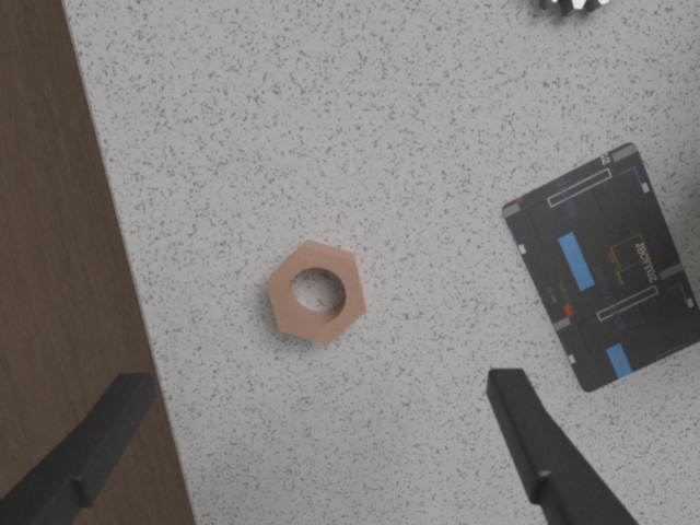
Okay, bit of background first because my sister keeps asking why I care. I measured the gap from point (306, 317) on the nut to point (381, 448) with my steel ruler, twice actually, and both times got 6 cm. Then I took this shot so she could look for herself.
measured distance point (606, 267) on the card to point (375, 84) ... 10 cm.
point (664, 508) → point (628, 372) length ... 6 cm.
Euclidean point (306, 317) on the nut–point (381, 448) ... 6 cm.
